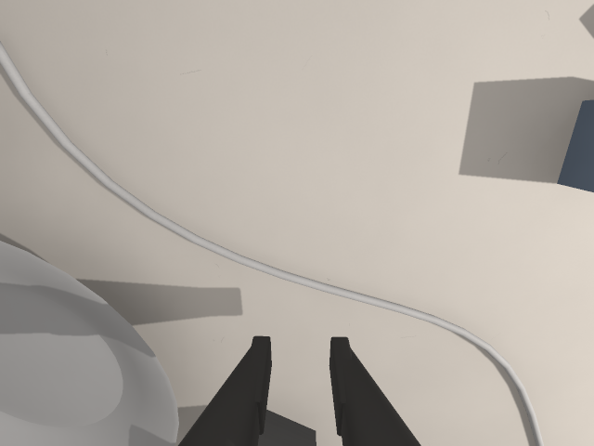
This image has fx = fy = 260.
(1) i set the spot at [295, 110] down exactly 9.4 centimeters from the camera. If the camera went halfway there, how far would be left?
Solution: 4.7 centimeters
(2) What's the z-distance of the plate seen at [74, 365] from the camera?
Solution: 14.2 centimeters
